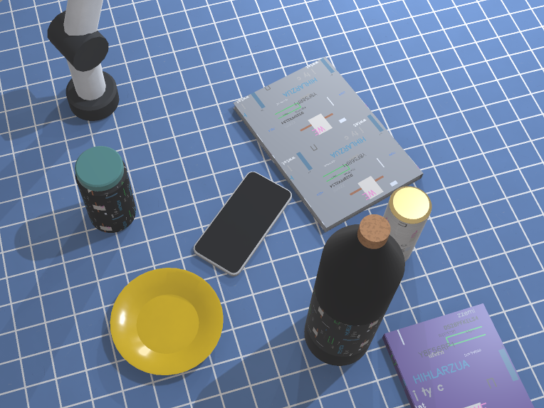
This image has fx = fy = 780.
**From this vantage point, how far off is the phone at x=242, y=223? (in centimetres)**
About 109 centimetres.

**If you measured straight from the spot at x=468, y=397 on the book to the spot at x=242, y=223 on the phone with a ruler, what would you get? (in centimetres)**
Straight line: 37.4 centimetres.

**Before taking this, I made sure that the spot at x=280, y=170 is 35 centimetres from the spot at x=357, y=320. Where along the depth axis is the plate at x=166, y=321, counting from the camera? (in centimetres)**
The camera is 103.4 centimetres from the plate at x=166, y=321.

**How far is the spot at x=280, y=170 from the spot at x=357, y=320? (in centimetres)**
Straight line: 35 centimetres.

